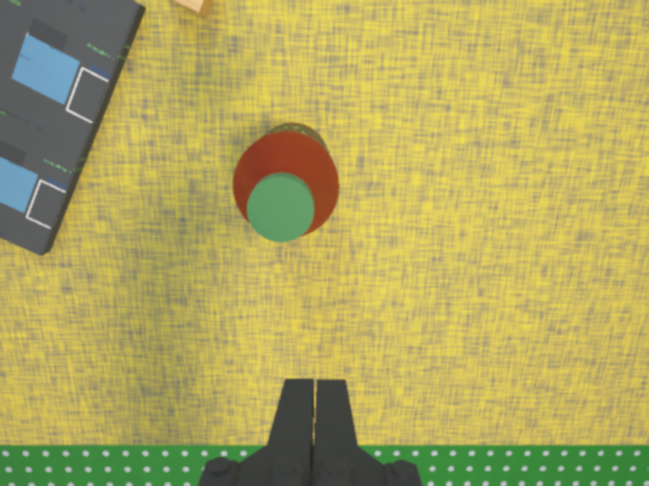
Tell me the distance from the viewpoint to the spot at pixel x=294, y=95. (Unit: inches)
Approx. 15 inches
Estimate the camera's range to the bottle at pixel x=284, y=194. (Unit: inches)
Approx. 8.2 inches
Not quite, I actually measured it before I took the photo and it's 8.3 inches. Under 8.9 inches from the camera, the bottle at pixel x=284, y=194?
Yes
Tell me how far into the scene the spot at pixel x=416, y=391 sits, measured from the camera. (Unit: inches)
Approx. 18.5 inches
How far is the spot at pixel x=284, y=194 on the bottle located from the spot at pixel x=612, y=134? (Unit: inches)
Approx. 13.1 inches
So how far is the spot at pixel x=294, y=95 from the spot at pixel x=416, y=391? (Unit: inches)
Approx. 12 inches
